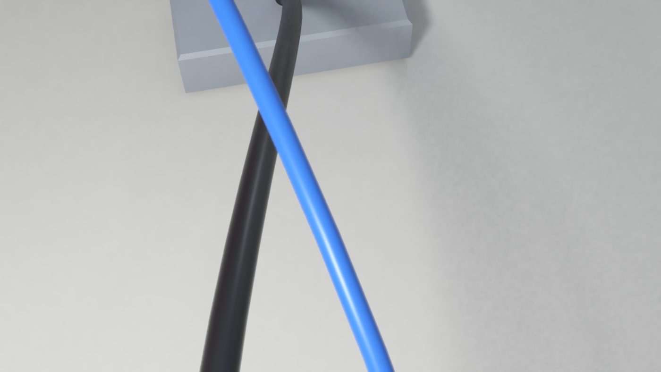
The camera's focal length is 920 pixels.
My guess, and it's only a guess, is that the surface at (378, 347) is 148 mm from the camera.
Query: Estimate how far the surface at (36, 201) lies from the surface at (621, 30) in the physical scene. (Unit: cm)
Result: 30.8 centimetres
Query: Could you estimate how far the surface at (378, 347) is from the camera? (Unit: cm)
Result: 19.2 centimetres
